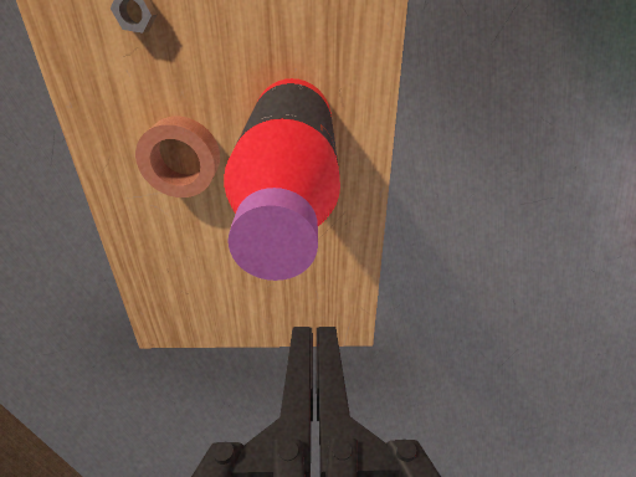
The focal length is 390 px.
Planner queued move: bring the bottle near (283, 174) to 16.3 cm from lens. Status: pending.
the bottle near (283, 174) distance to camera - 14.3 cm
